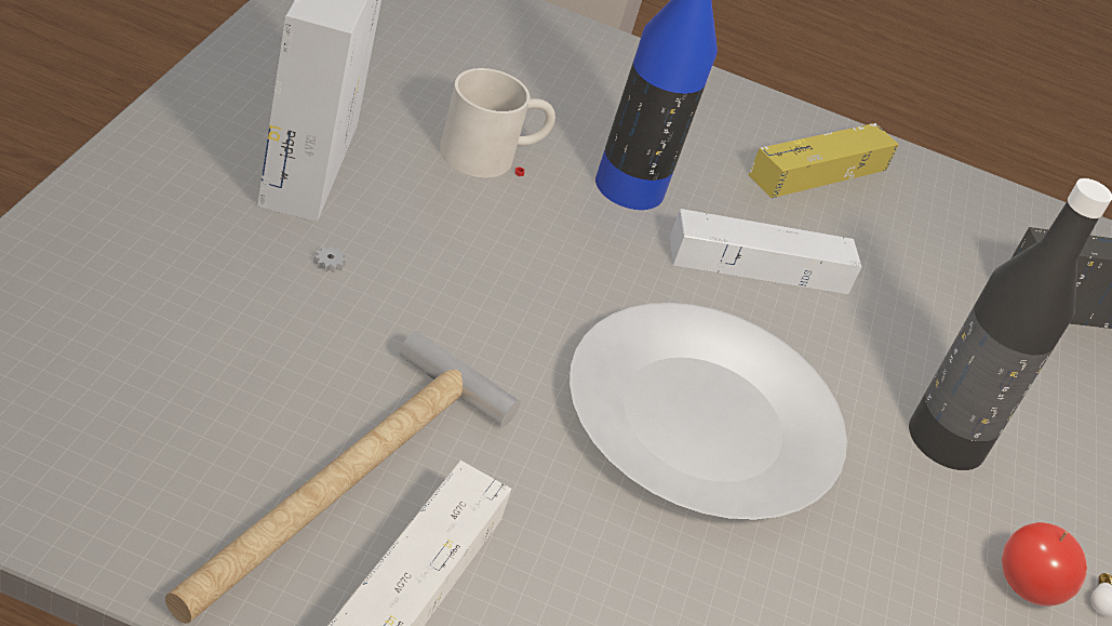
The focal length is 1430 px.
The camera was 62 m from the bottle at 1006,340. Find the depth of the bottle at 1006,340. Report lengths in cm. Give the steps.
62 m can't be right, so I'll go by the picture.
Actual size ≈ 7.5 cm
Edges: (977, 299), (1056, 344)
Size in pixels = sqrt((1056 - 977)^2 + (344 - 299)^2) = 91 px
Depth = focal length * actual size / size in pixels = 1430 * 7.5 / 91 = 117.9 cm
